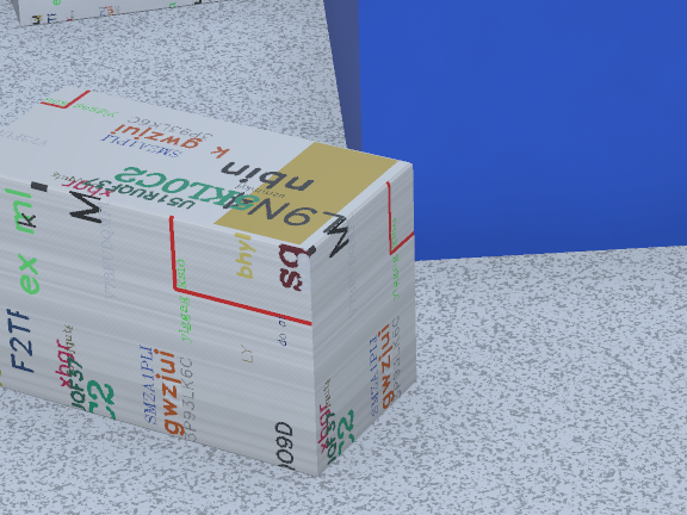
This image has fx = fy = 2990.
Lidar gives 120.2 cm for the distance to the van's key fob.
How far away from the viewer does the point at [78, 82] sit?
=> 112.2 cm
